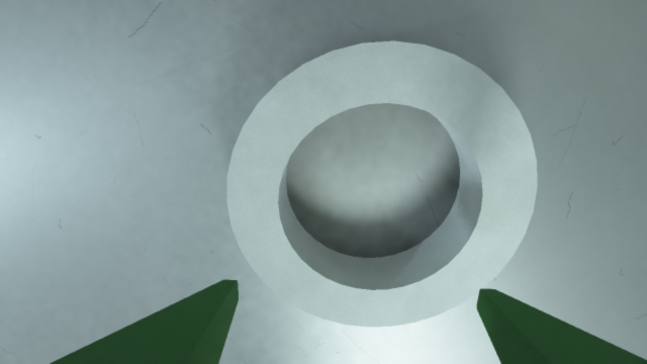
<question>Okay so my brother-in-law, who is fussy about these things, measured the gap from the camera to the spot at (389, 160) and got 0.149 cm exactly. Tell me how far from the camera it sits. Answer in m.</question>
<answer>About 0.149 m, going by the photo. Is 0.149 cm a typo?</answer>
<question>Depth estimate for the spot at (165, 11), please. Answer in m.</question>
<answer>roughly 0.131 m</answer>
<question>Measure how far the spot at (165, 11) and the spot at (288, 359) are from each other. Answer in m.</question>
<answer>roughly 0.176 m</answer>
